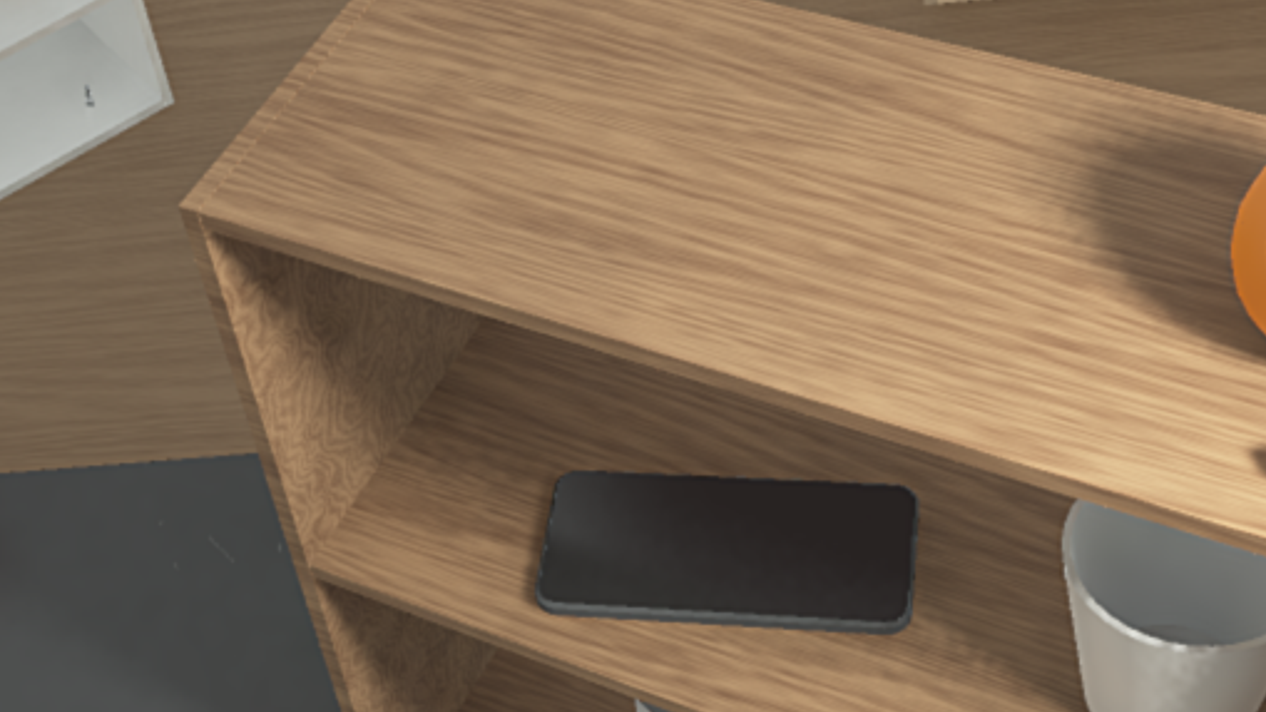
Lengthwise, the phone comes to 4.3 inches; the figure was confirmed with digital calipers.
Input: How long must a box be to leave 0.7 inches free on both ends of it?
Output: That would be 5.7 inches.
